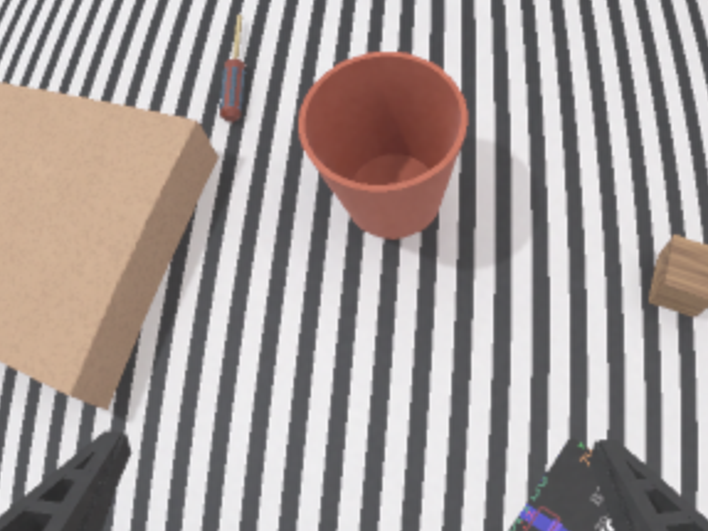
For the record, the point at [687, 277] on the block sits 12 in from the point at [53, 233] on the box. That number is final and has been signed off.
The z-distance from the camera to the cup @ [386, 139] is 12.9 in.
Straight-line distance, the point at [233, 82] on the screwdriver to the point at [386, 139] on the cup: 3.8 in.
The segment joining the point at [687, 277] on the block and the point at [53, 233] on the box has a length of 12 in.
